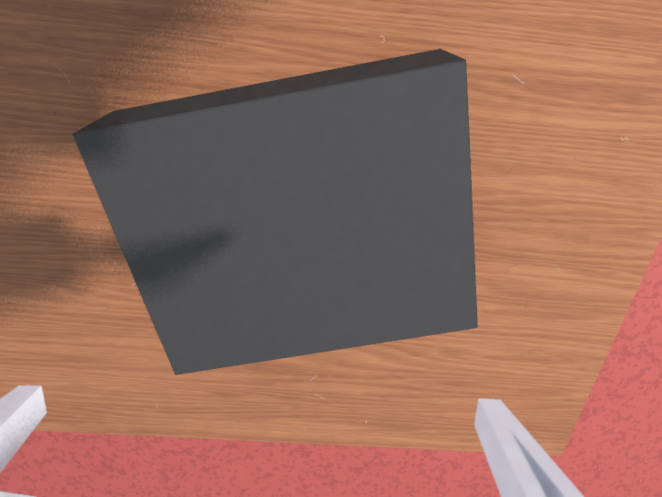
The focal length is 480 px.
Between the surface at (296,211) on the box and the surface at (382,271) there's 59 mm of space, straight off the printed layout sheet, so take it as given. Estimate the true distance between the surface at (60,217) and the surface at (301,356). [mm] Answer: 188 mm
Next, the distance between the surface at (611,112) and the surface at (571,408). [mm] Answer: 238 mm
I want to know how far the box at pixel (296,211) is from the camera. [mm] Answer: 250 mm
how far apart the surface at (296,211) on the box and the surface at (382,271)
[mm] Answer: 59 mm
